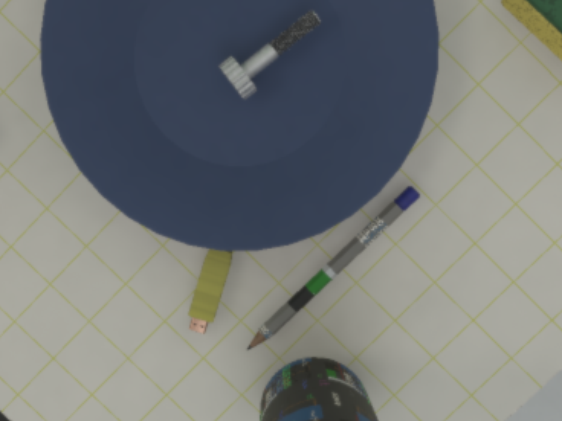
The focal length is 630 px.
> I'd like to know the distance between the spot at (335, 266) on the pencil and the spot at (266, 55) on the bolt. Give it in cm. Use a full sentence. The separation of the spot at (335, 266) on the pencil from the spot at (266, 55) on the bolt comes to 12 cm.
The direct distance between the spot at (335, 266) on the pencil and the spot at (266, 55) on the bolt works out to 12 cm.
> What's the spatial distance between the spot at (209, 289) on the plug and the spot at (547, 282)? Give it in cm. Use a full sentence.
Taking depth into account, the spot at (209, 289) on the plug and the spot at (547, 282) are 19 cm apart.
